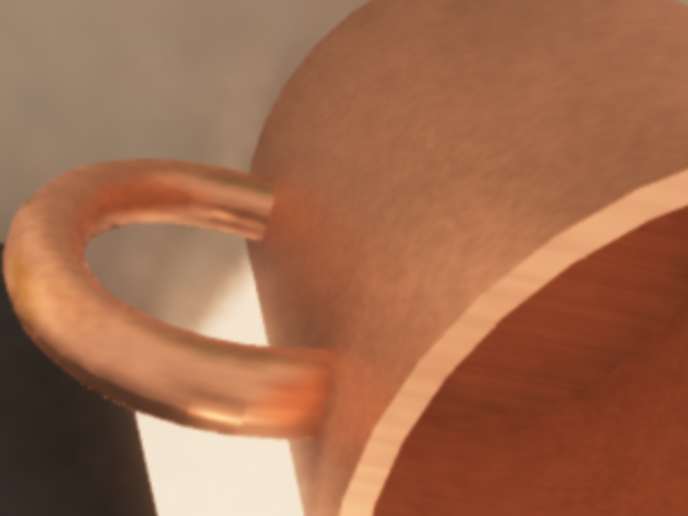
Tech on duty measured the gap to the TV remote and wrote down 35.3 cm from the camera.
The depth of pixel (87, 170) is 15.4 cm.
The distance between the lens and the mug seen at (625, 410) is 21 cm.
